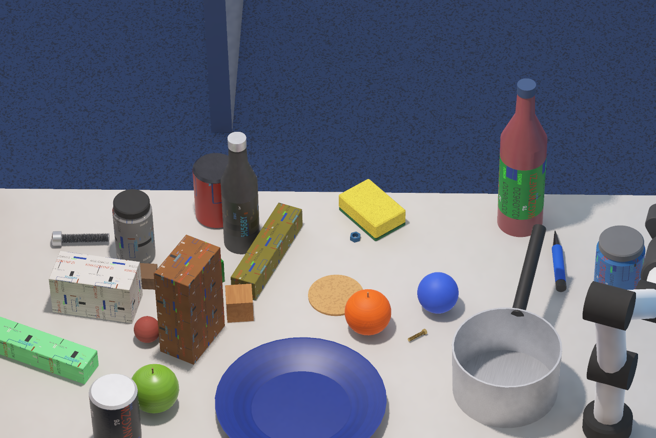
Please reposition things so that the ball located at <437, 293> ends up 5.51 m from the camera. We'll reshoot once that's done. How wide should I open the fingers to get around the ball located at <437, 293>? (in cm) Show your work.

Distance ≈ 424.6 cm
Edge pixels: (423, 278), (452, 307)
Apparent size = √((452 − 423)² + (307 − 278)²) = 41 px
Focal length ≈ 2660 px
Real size = distance × apparent size ÷ focal length = 424.6 × 41 ÷ 2660 = 6.5 cm
